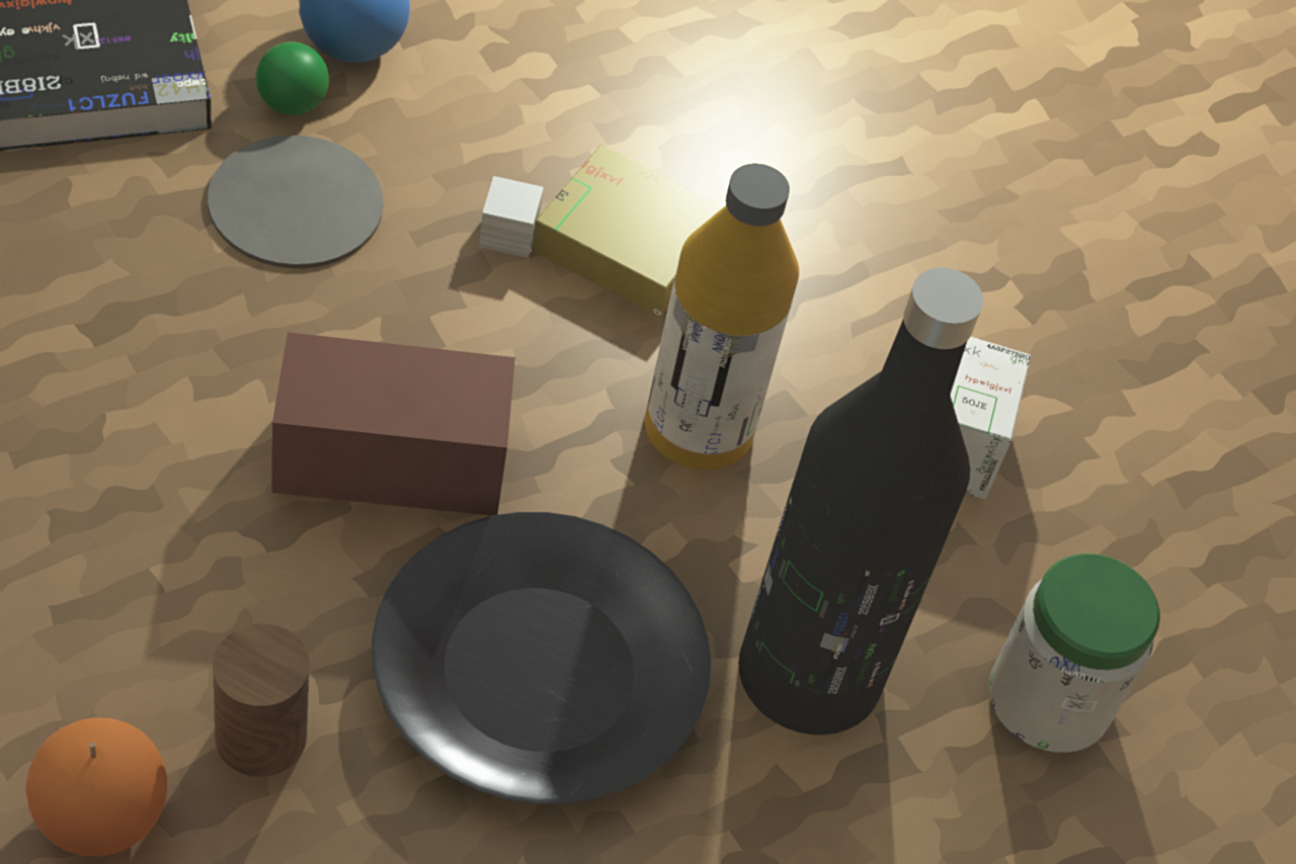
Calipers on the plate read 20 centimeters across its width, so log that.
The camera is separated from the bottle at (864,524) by 121.8 centimeters.
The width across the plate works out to 20 centimeters.
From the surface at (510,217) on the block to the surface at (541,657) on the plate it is 32.7 centimeters.
